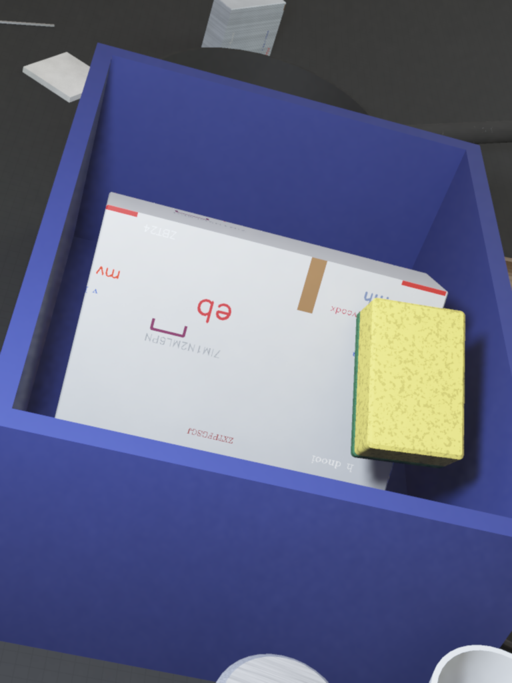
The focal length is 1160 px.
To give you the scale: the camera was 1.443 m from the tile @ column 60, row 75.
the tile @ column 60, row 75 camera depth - 1.443 m
